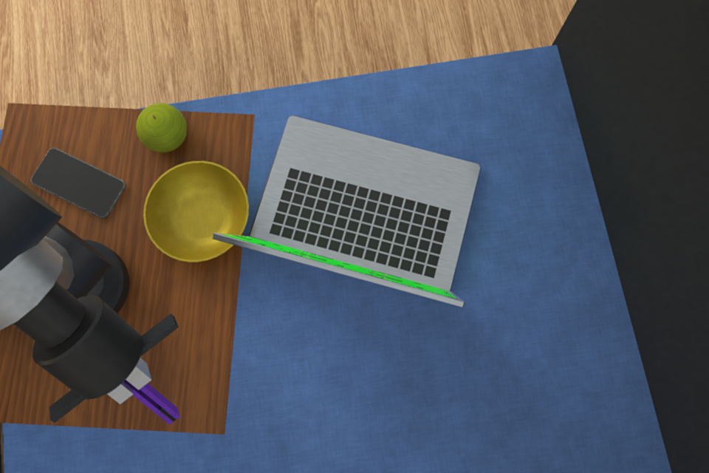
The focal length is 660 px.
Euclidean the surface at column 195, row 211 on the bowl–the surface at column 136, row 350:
504 mm.
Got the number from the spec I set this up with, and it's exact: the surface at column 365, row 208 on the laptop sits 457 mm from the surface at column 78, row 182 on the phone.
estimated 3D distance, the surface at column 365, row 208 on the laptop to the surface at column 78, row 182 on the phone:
457 mm.
